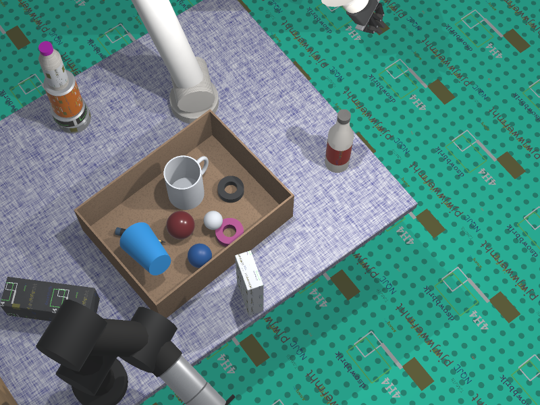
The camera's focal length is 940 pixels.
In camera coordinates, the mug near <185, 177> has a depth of 229 cm.
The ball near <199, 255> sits 215 cm from the camera.
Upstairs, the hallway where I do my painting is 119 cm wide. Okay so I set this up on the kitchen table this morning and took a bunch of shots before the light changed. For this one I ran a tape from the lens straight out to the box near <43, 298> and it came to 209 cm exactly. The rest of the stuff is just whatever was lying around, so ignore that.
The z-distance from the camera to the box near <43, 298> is 209 cm.
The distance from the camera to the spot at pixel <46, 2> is 338 cm.
